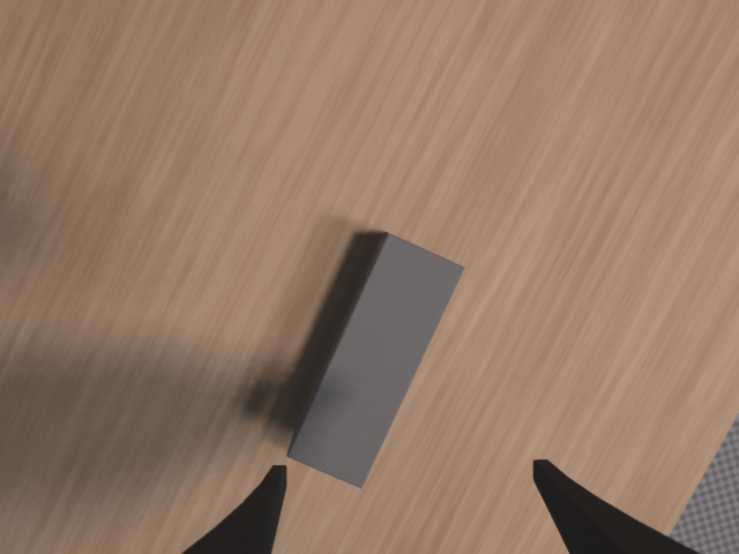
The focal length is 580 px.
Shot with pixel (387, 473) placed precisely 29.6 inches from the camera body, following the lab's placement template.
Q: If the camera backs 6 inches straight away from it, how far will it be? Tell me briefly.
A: That would be 35.6 inches.
